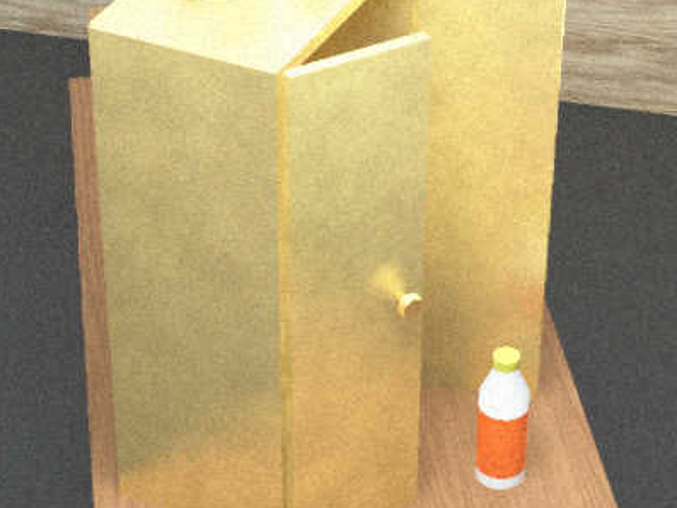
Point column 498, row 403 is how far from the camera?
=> 245 cm
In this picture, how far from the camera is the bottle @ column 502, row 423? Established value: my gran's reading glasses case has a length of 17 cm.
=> 247 cm
